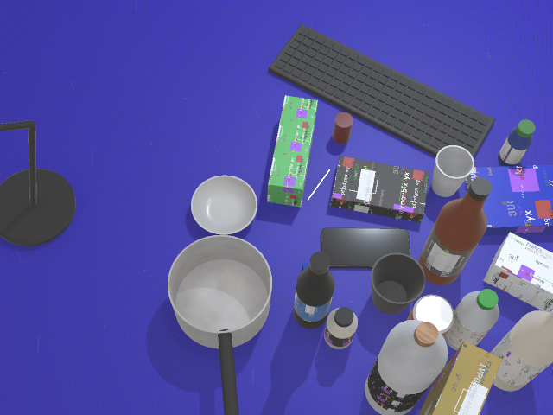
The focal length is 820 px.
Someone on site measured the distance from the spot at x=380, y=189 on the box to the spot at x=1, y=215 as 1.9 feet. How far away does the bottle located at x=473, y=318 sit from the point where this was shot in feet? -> 3.5
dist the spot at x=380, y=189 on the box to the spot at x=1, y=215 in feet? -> 1.9
